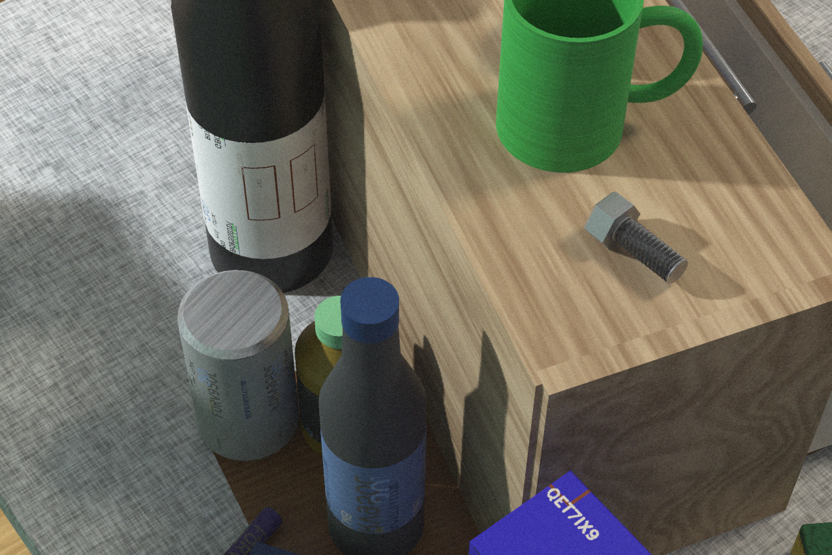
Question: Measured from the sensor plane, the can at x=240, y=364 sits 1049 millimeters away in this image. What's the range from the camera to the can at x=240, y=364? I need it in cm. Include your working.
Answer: Depth = 104.9 cm (from the question)
Answer: 104.9 cm
